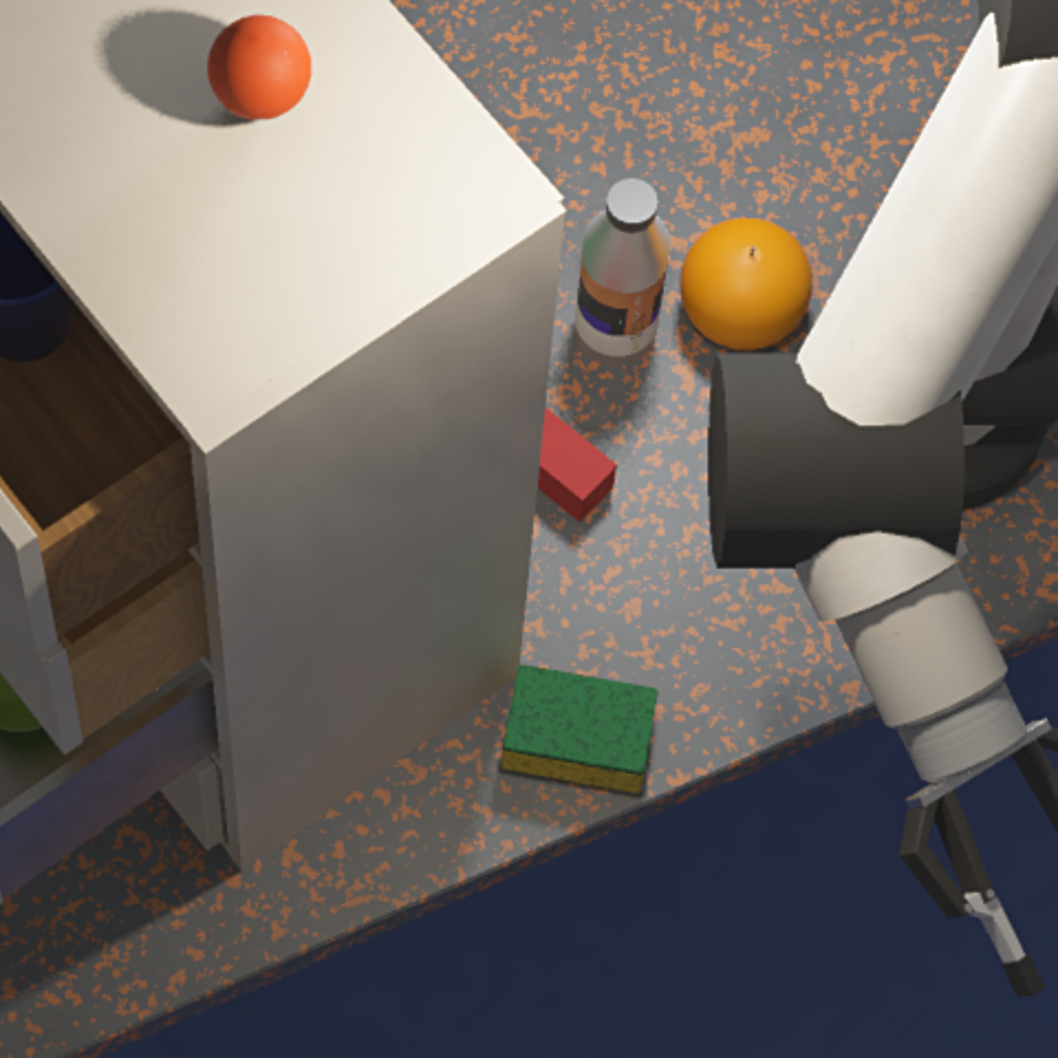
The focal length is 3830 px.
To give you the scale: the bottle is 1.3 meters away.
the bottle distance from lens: 1.3 meters
